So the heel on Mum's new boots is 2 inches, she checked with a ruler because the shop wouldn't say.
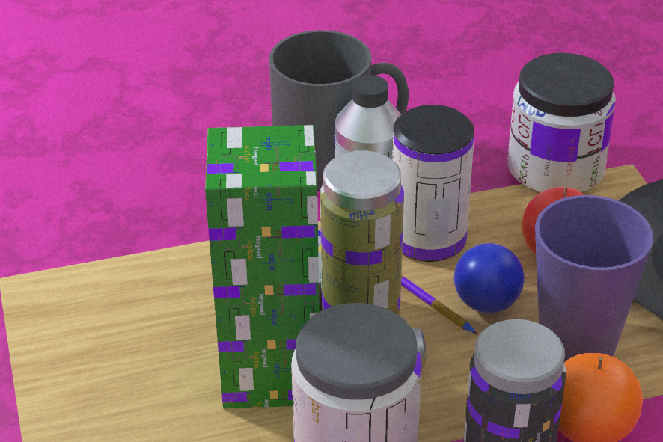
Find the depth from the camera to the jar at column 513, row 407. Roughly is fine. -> Roughly 37 inches.
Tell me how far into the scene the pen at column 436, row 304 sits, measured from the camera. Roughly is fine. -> Roughly 45 inches.
